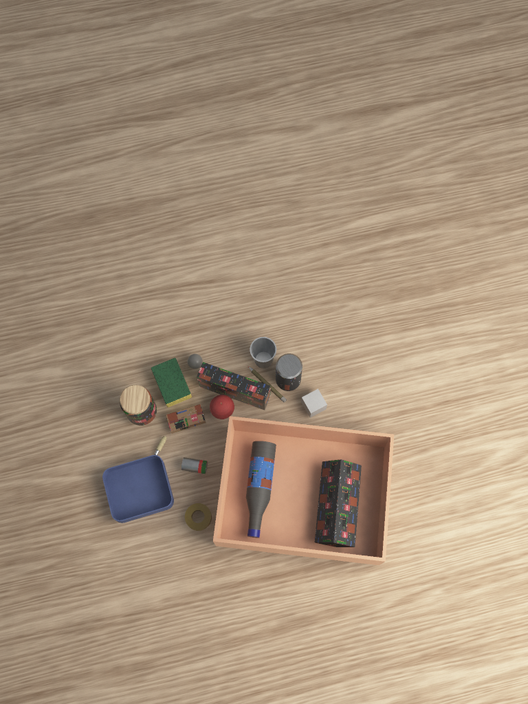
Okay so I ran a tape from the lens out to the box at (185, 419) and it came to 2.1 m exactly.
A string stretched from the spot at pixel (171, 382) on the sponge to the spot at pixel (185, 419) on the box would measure 0.1 m.
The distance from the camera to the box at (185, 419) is 2.1 m.
